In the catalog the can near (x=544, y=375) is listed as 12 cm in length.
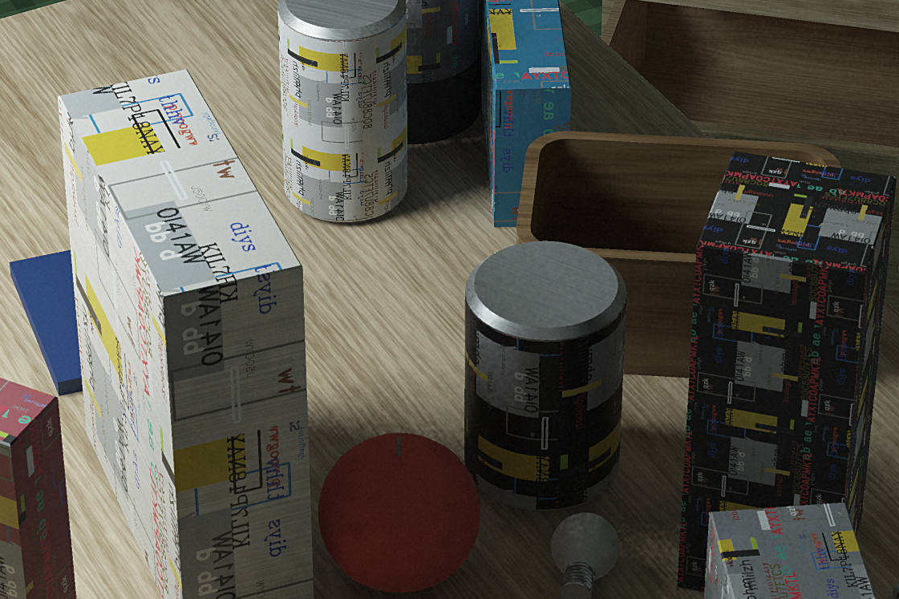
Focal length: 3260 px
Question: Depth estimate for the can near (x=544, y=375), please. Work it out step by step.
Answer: Actual size ≈ 12.0 cm (from the question)
Edge pixels: (542, 512), (546, 241)
Size in the image = √((546 − 542)² + (512 − 241)²) = 271 px
Depth = focal length × actual size / size in the image = 3260 × 12.0 / 271 = 144.4 cm
